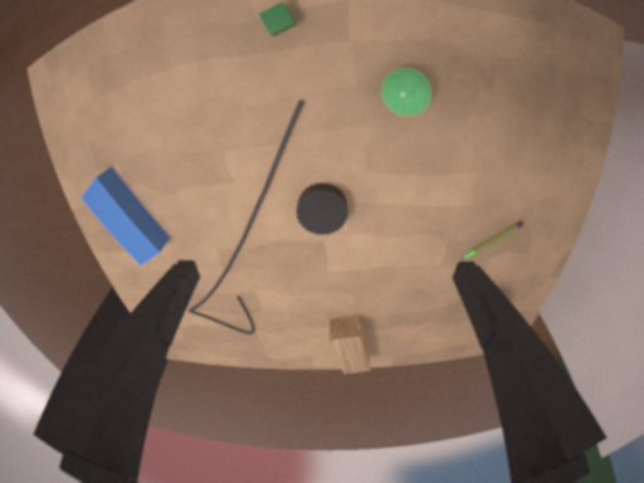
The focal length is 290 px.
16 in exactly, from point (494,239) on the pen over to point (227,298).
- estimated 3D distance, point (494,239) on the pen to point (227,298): 16 in
